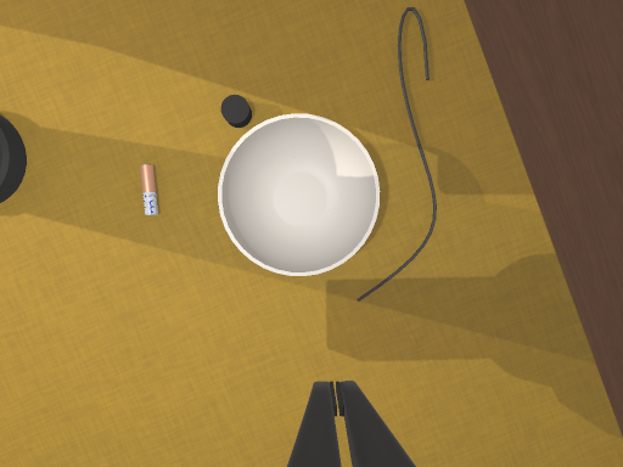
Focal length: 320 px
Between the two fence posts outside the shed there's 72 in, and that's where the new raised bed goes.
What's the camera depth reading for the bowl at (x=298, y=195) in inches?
11
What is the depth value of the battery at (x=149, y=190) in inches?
11
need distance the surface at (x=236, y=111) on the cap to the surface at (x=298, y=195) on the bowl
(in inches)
4
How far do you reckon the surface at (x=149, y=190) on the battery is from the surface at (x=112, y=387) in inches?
7
